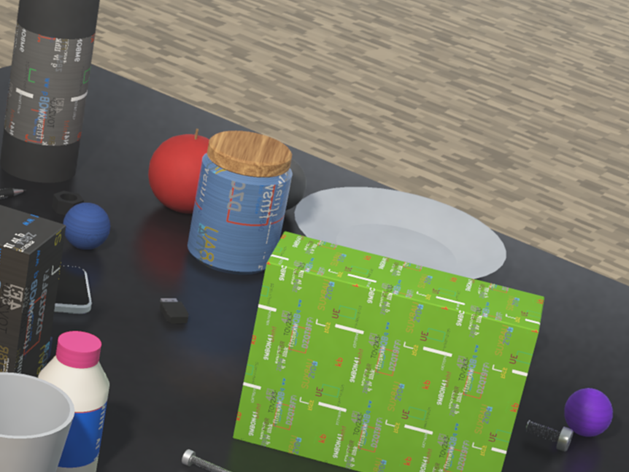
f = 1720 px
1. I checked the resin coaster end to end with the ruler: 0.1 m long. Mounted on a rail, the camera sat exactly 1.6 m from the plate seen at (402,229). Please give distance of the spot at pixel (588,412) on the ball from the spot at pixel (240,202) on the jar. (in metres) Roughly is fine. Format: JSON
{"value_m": 0.3}
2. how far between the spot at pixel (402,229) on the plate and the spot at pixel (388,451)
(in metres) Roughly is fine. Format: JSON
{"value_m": 0.4}
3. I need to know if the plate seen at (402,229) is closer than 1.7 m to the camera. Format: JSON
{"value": true}
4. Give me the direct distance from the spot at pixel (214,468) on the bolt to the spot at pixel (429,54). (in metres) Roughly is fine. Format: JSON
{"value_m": 3.1}
